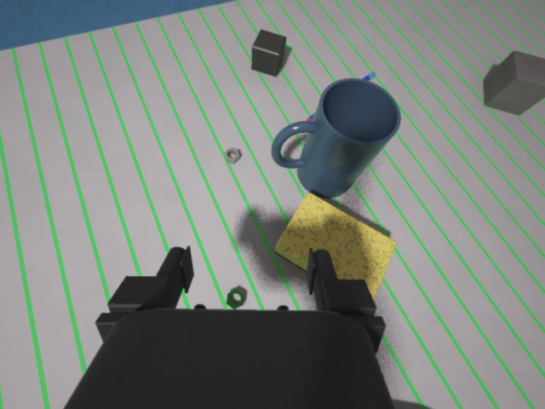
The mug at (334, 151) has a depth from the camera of 23 centimeters.
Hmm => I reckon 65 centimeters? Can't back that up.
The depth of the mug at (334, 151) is 23 centimeters.
